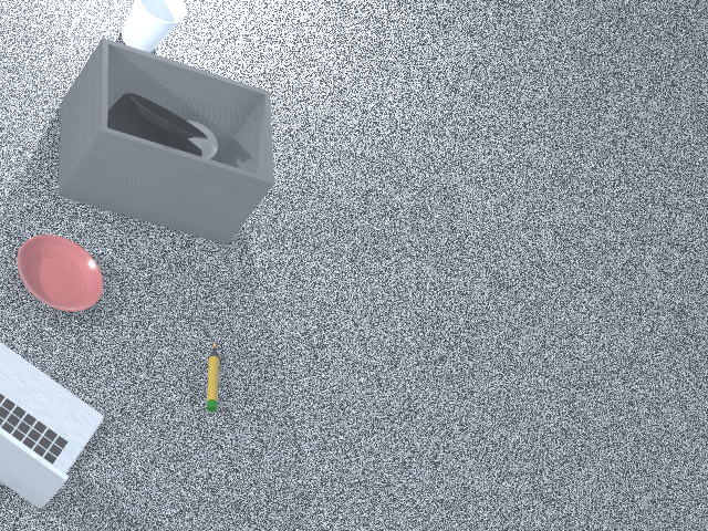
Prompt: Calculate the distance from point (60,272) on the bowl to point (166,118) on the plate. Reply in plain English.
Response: The 3D distance between point (60,272) on the bowl and point (166,118) on the plate comes to 1.1 feet.

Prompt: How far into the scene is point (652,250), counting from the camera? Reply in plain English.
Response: The camera is separated from point (652,250) by 15.7 feet.

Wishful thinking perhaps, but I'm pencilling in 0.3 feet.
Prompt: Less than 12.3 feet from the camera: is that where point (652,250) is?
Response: Nope.

